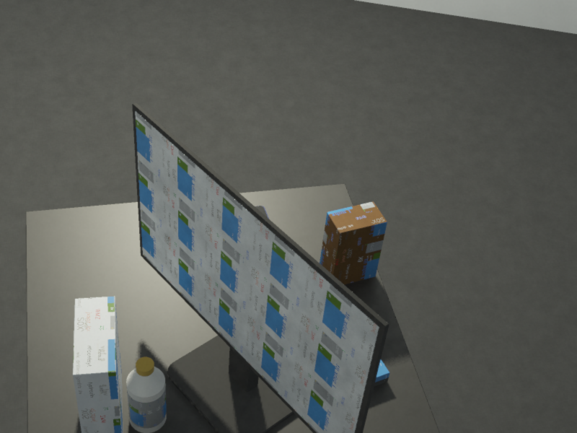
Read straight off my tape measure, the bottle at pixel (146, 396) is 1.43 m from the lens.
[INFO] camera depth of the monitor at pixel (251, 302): 1.38 m
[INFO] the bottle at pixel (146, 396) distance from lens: 1.43 m
